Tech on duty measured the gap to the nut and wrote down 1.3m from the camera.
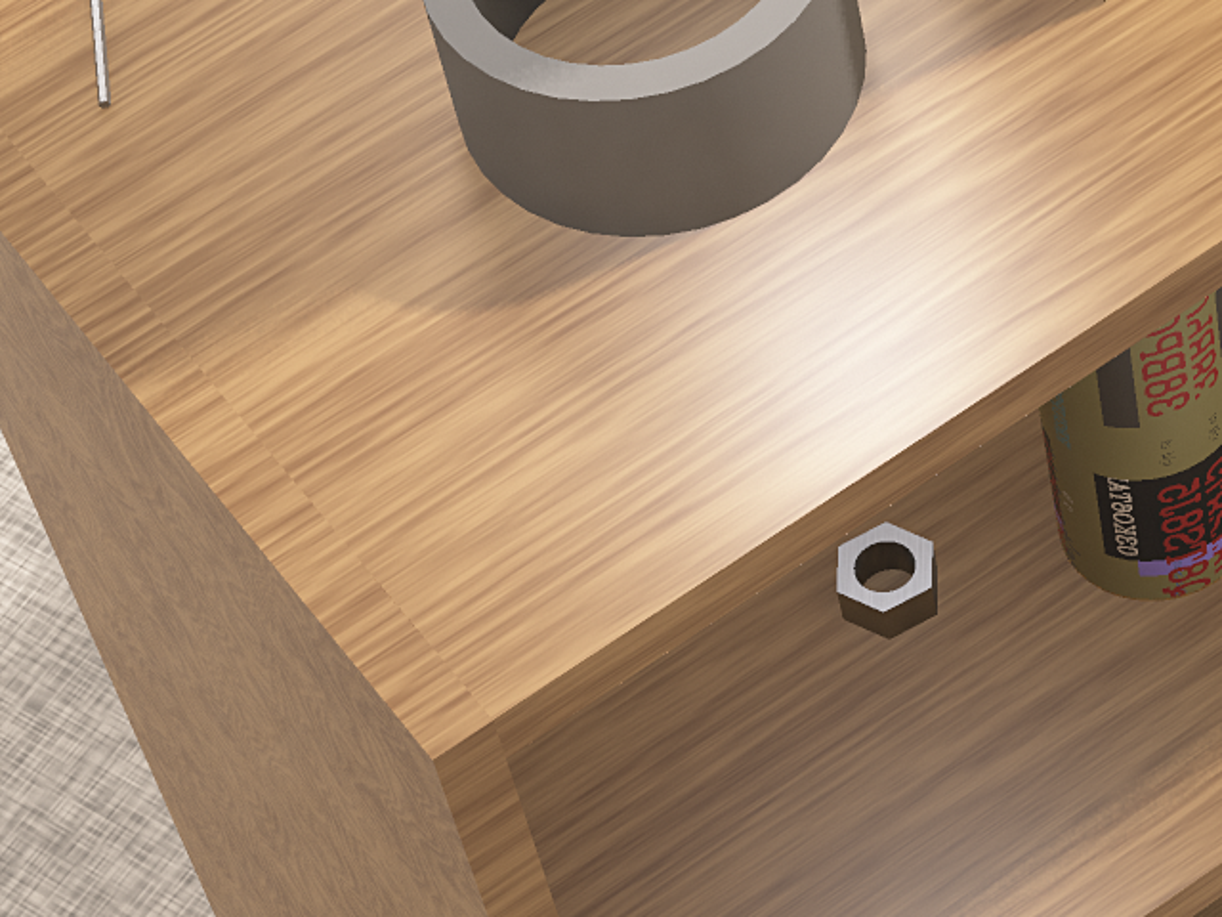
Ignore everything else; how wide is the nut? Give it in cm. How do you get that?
Distance = 130.0 cm (given)
Opposite edges: (839, 580), (936, 580)
Apparent span = 936 - 839 = 97 px
Focal length ≈ 4960 px
True span = distance × apparent span / focal length = 130.0 × 97 / 4960 = 2.5 cm
